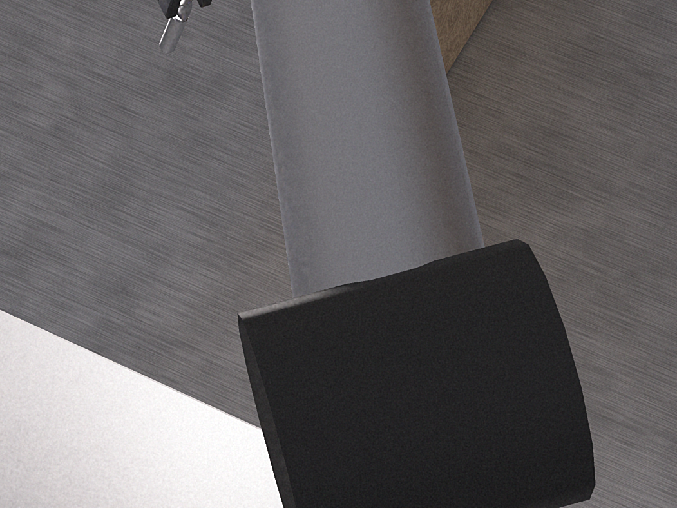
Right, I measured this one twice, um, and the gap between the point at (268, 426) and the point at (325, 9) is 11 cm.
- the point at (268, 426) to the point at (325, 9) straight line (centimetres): 11
